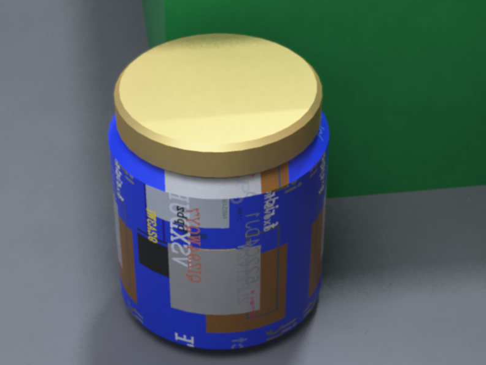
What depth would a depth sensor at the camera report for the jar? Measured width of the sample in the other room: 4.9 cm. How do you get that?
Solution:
Actual size ≈ 7.9 cm
Endpoints: (114, 200), (326, 182)
Size in the image = √((326 - 114)² + (200 - 182)²) = 213 px
Focal length ≈ 1280 px
Distance from the camera = focal length · actual size / size in the image = 1280 · 7.9 / 213 = 47.5 cm
